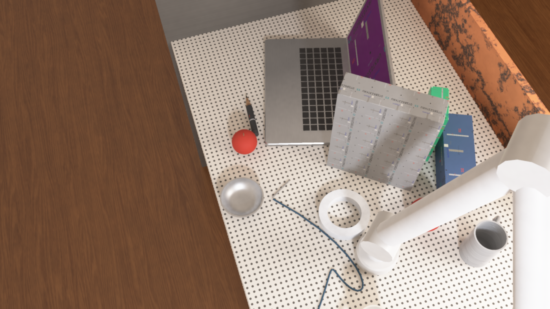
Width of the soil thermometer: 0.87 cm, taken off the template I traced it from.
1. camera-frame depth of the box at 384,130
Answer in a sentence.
I'd say 104 cm.
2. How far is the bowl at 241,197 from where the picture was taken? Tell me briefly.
Somewhere near 120 cm.
